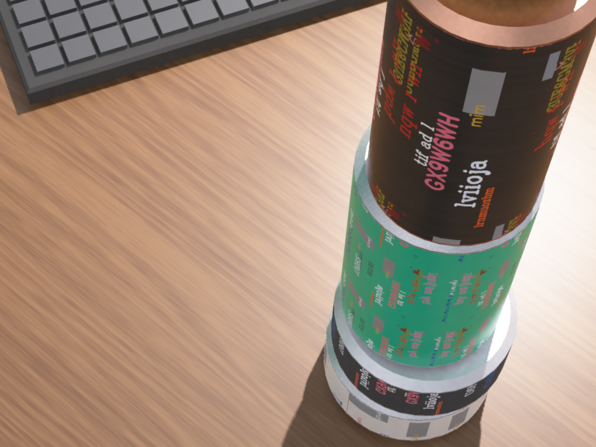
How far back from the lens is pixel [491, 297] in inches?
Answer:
19.8
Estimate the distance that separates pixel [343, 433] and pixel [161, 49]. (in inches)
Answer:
9.9
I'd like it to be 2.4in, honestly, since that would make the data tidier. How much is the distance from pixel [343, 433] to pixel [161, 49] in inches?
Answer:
9.9
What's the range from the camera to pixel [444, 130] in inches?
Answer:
15.5
